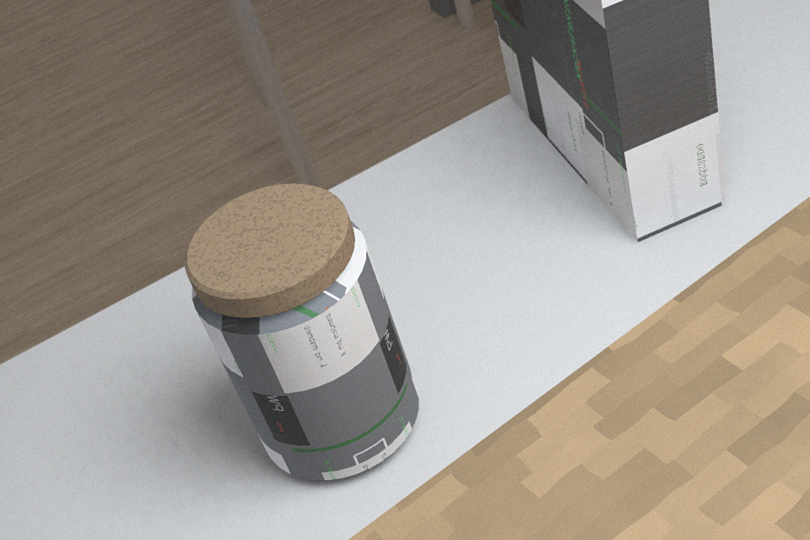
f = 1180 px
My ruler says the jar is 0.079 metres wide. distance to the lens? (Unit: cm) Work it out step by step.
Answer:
Physical size ≈ 7.9 cm, as given
Edges: (227, 371), (383, 293)
Size in the image = sqrt((383 - 227)^2 + (371 - 293)^2) = 174 px
Depth = focal length * physical size / size in the image = 1180 * 7.9 / 174 = 53.6 cm
